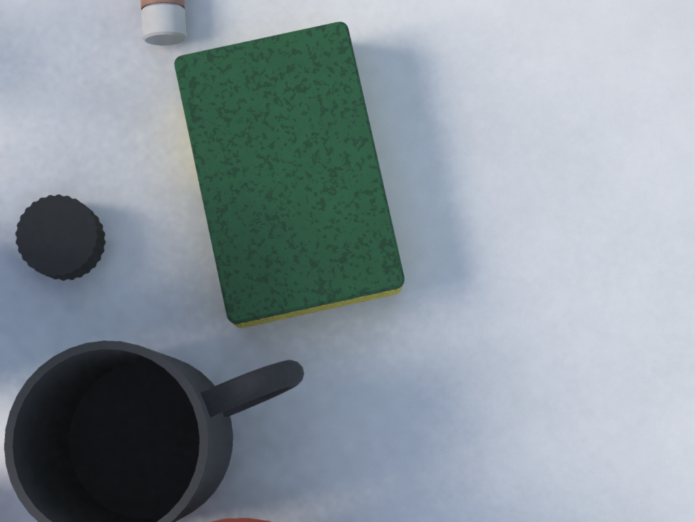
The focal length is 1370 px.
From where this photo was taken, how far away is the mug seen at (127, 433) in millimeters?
572 millimetres
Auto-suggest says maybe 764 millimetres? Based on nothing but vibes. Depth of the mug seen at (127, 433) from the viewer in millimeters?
572 millimetres
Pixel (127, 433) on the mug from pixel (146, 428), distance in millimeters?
8 millimetres
